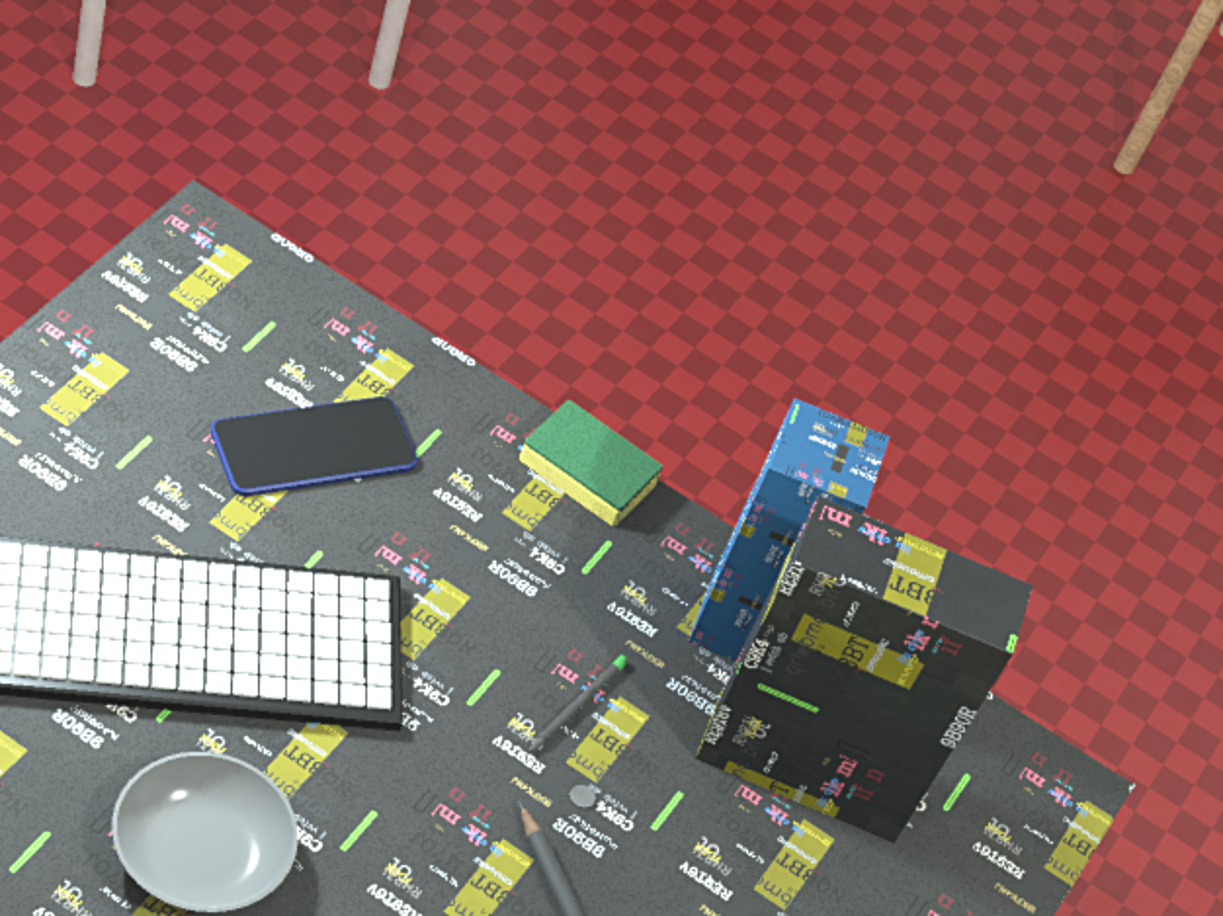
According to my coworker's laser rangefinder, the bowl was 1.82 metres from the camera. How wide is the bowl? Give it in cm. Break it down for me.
Distance = 182.0 cm (given)
Edges: (112, 832), (295, 832)
Apparent span = 295 − 112 = 183 px
Focal length ≈ 2720 px
Physical span = distance × apparent span / focal length = 182.0 × 183 / 2720 = 12.2 cm
